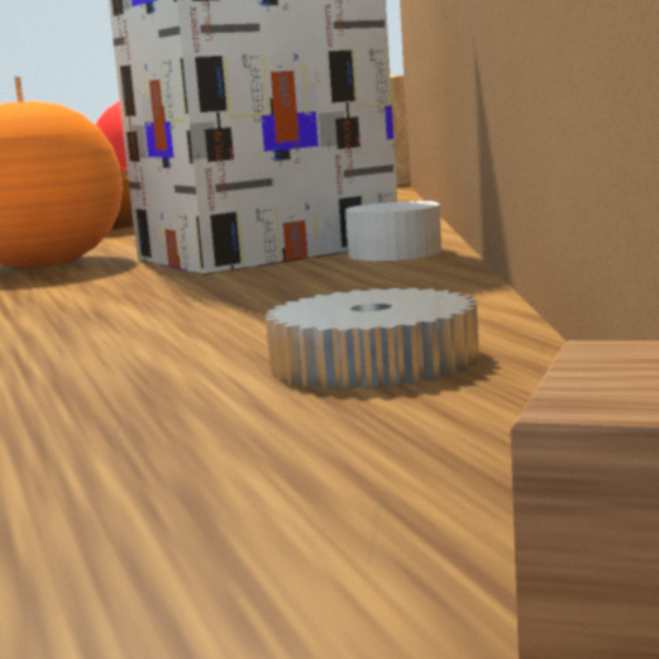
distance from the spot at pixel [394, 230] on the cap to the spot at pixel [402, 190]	0.302 meters
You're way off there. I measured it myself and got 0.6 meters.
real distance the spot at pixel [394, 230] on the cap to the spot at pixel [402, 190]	0.6 meters
